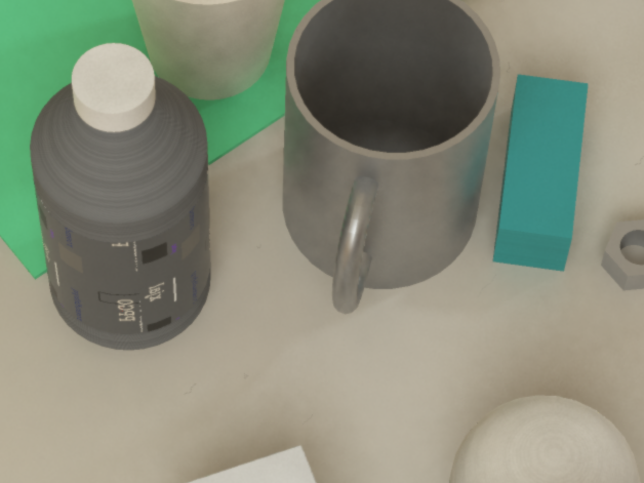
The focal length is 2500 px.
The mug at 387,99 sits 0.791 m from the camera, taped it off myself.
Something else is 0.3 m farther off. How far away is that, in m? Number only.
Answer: 1.091
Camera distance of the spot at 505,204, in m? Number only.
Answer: 0.767
